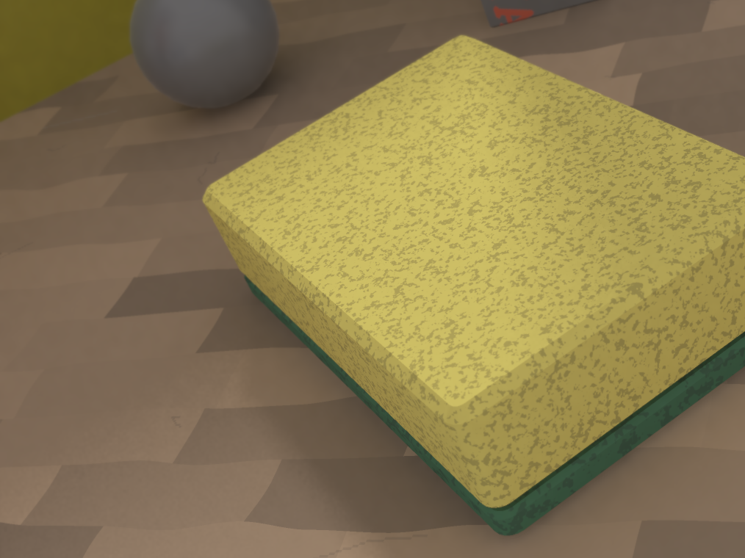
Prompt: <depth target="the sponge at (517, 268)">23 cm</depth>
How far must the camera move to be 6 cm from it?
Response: It works out to 17 cm.

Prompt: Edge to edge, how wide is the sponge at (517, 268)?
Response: 8.1 cm

